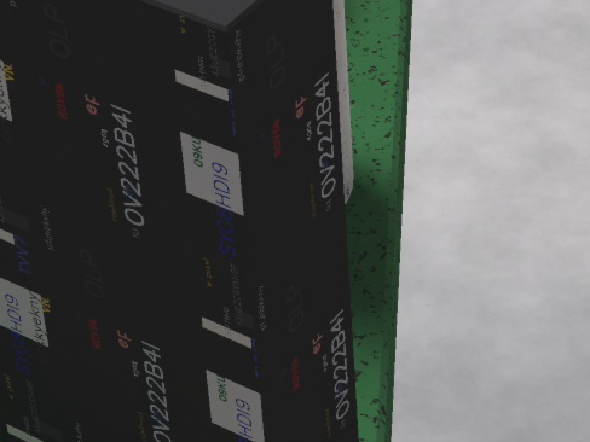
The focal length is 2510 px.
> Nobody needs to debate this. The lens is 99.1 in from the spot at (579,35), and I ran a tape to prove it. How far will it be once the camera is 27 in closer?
It works out to 72.1 in.
